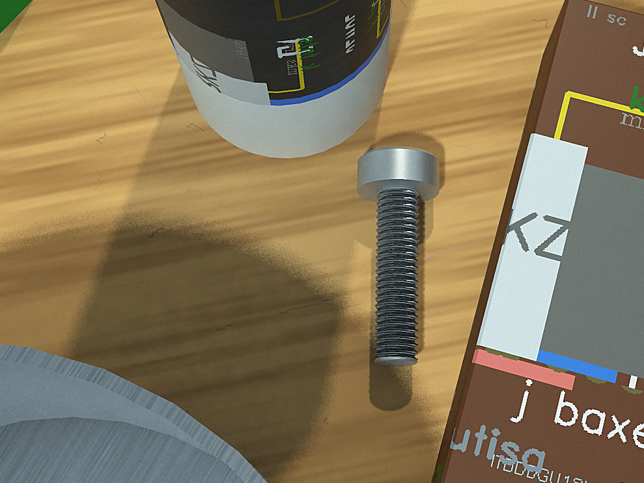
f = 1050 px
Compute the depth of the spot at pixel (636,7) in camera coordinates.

approximately 12.4 inches

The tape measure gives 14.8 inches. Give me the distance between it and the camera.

14.8 inches

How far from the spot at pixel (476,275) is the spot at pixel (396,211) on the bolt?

approximately 1.5 inches

